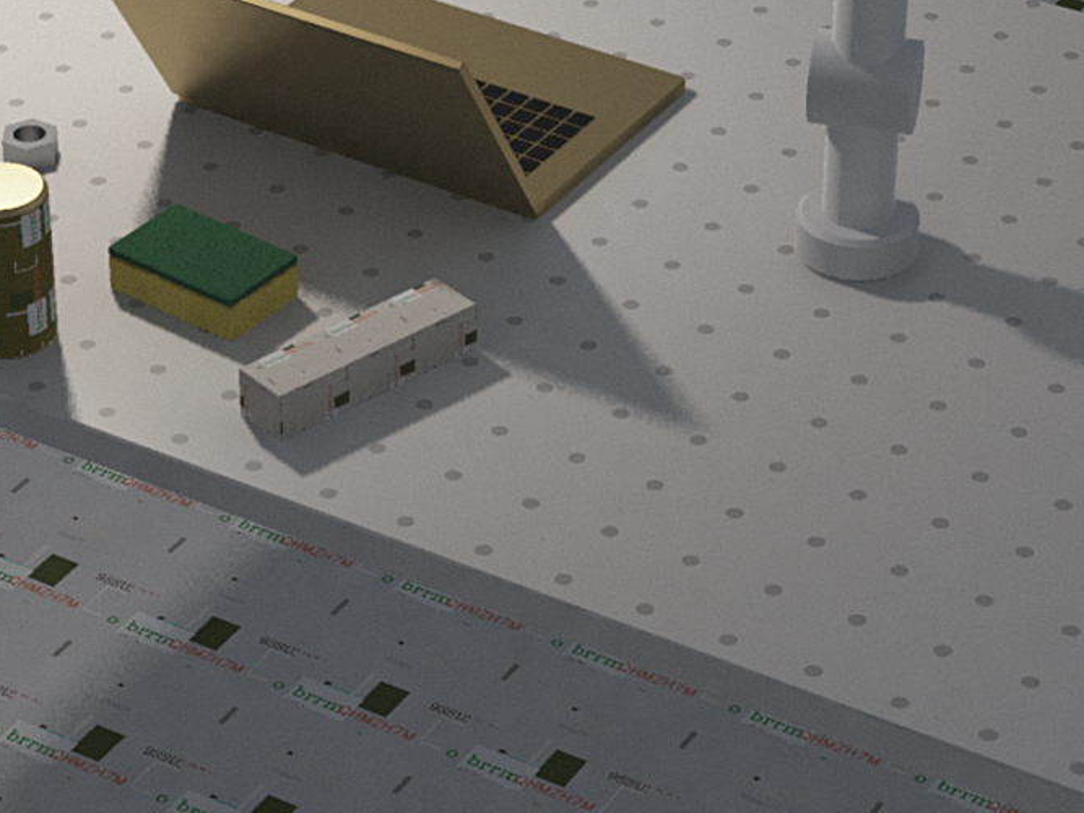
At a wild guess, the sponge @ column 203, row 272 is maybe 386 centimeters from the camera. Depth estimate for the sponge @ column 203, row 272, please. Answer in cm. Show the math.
Actual size ≈ 12.5 cm
Opposite edges: (122, 237), (283, 306)
Apparent size = √((283 − 122)² + (306 − 237)²) = 175 px
Focal length ≈ 4170 px
Distance = focal length × actual size / apparent size = 4170 × 12.5 / 175 = 297.9 cm
